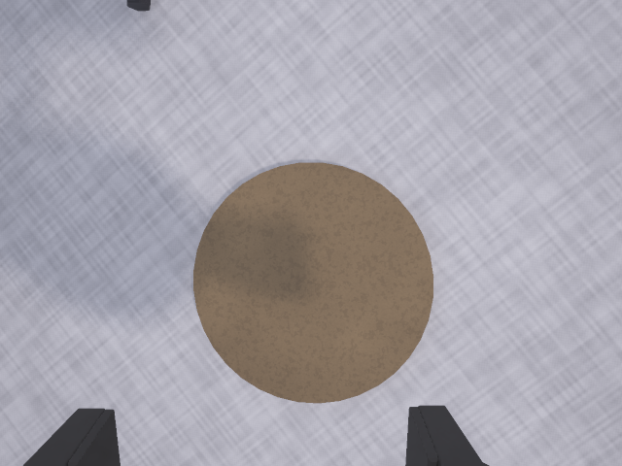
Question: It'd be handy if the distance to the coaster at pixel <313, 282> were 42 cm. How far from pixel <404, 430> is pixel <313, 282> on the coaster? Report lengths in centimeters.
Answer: 7.4 cm

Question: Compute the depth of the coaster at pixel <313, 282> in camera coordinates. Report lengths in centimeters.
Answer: 19.1 cm

